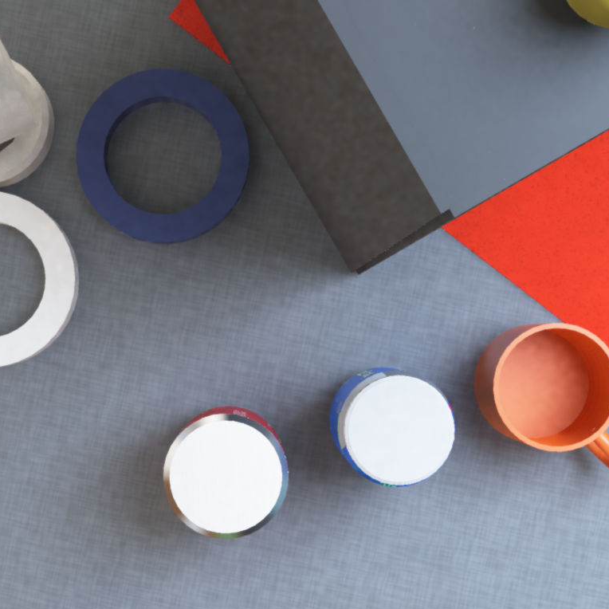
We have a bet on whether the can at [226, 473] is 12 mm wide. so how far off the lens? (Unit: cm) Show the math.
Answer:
Physical size ≈ 7.3 cm
Edge pixels: (163, 472), (288, 472)
Size in pixels = 288 - 163 = 125 px
Focal length ≈ 1540 px
Depth = focal length * physical size / size in pixels = 1540 * 7.3 / 125 = 89.9 cm
